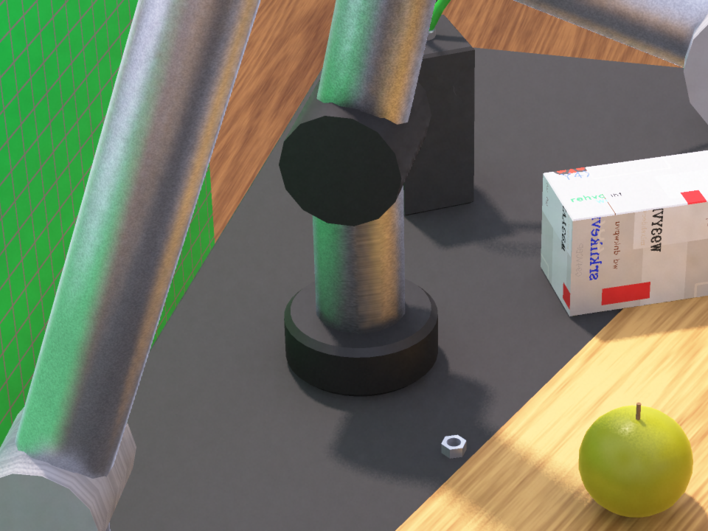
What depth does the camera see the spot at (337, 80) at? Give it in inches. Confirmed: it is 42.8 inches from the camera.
42.8 inches
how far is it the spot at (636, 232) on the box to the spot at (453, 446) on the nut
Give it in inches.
6.7 inches
